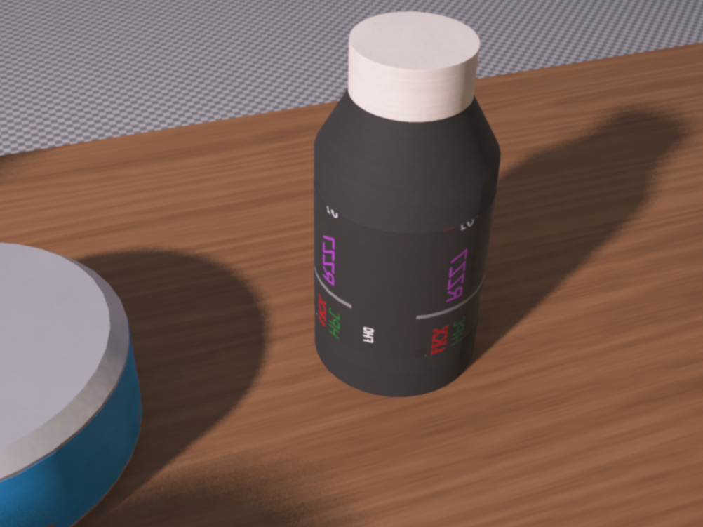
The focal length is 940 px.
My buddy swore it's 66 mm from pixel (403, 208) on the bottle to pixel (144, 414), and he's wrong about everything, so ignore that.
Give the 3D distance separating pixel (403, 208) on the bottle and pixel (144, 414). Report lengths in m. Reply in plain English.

Pixel (403, 208) on the bottle and pixel (144, 414) are 0.092 m apart.

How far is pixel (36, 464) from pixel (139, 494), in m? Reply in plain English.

Going straight from pixel (36, 464) to pixel (139, 494) covers 0.037 m.

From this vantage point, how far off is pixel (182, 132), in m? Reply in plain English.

The range from the camera to pixel (182, 132) is 0.361 m.

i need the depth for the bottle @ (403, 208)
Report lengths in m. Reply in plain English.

The bottle @ (403, 208) has a depth from the camera of 0.217 m.

